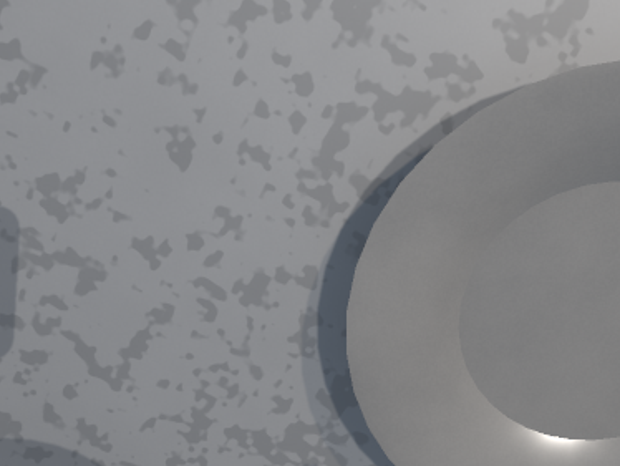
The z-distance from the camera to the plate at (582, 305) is 7.5 in.
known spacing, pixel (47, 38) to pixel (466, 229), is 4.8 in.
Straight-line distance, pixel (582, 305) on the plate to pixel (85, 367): 6.1 in.
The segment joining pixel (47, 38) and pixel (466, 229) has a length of 4.8 in.
